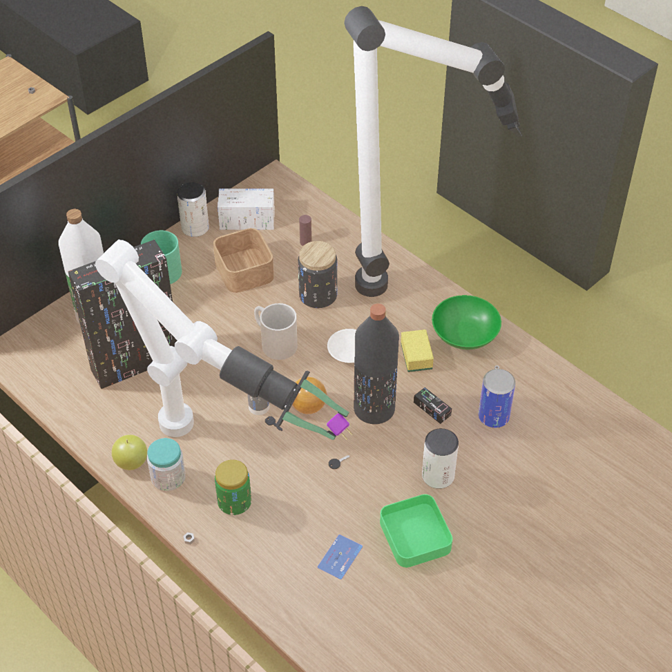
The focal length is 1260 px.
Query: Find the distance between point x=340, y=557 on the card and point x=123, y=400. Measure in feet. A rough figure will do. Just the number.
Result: 2
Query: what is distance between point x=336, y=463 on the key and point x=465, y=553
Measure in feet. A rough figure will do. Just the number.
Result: 1
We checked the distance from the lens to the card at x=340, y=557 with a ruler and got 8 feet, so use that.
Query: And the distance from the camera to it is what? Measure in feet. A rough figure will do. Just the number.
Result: 8
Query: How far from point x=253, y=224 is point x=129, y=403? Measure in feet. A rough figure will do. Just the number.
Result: 2
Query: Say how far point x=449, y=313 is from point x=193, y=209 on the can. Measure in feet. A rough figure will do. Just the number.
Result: 2
